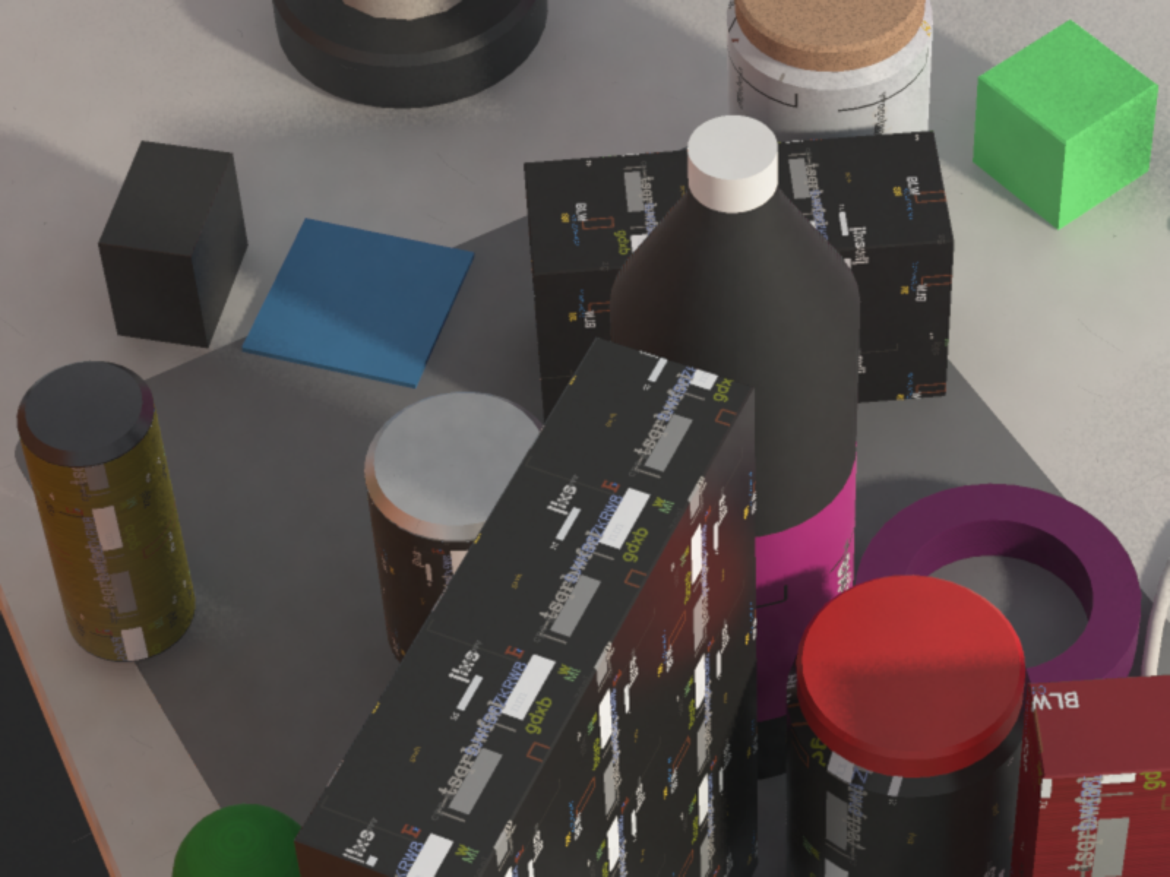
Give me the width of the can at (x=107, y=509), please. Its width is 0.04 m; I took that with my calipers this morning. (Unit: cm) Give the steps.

True size ~ 4.0 cm (from the question)
There's nothing to calculate: the width is 4.0 cm.
